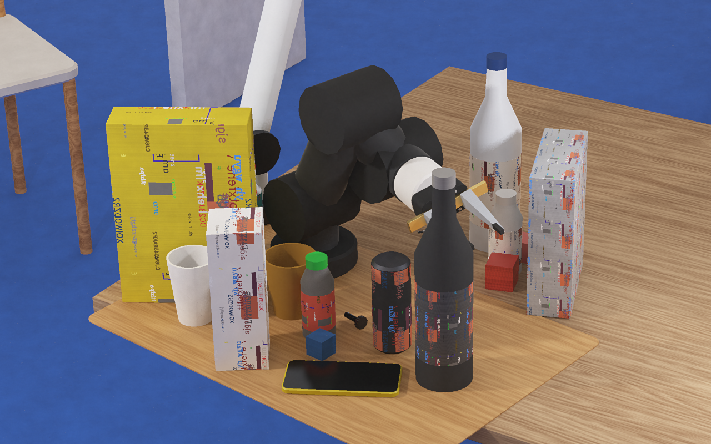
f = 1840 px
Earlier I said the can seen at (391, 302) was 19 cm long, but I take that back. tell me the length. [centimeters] 14
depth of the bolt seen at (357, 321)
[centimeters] 255
